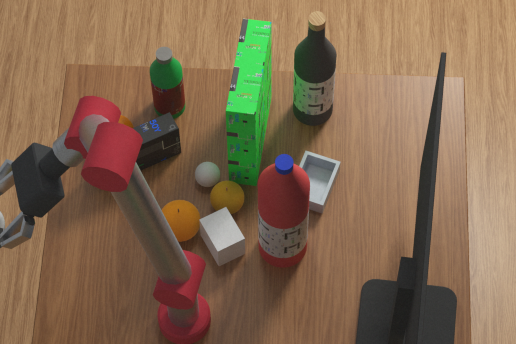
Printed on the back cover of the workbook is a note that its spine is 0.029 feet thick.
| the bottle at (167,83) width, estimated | 0.2 feet |
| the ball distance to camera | 9 feet |
